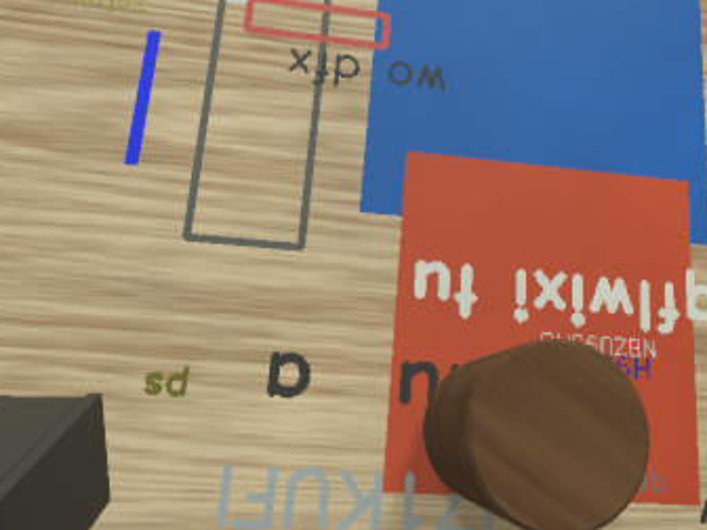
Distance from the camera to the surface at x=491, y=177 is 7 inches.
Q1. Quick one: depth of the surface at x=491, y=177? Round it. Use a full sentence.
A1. The camera is separated from the surface at x=491, y=177 by 7 inches.

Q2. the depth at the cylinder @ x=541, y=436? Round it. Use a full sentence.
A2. The z-distance from the camera to the cylinder @ x=541, y=436 is 5 inches.

